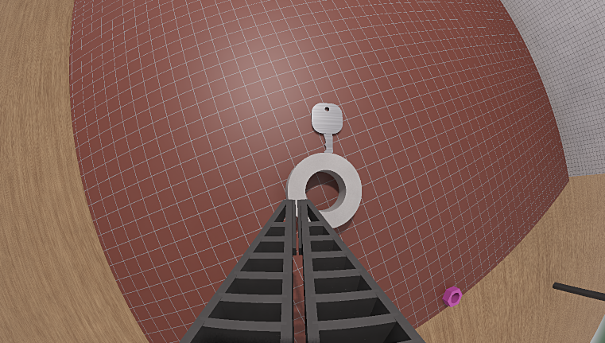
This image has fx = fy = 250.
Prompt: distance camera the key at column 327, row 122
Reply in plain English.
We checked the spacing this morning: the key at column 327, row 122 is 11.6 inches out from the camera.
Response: The scene depth at the key at column 327, row 122 is 11.6 inches.

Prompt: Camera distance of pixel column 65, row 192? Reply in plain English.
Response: The z-distance from the camera to pixel column 65, row 192 is 42 inches.

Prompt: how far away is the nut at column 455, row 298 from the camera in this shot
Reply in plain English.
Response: The range from the camera to the nut at column 455, row 298 is 12 inches.

